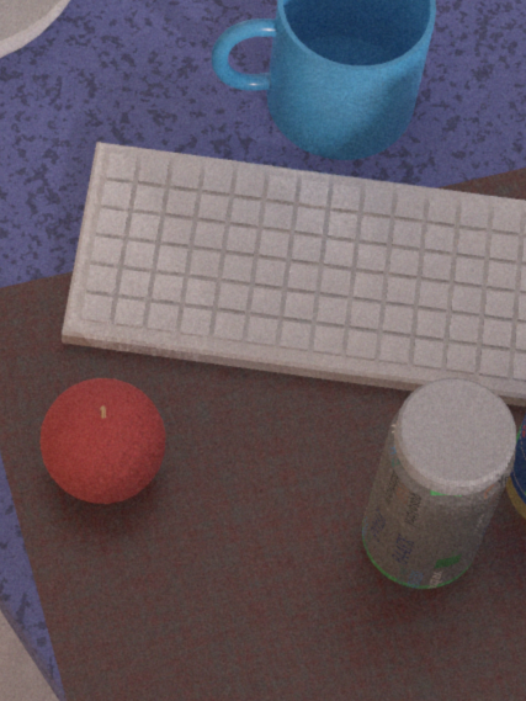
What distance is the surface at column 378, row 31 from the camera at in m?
1.315
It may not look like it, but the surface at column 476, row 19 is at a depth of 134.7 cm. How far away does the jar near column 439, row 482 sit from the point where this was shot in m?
1.048
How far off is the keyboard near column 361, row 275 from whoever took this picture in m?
1.239
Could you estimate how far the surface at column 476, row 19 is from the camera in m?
1.347
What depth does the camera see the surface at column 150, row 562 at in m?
1.169
